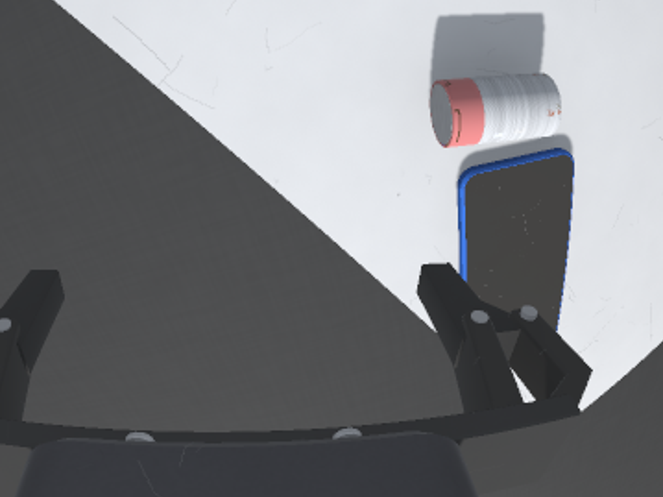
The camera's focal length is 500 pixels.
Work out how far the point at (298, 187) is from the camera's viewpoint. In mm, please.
Looks like 259 mm.

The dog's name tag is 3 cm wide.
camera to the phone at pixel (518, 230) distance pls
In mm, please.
About 285 mm from the camera.

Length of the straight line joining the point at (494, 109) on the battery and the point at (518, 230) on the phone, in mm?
They're about 91 mm apart.

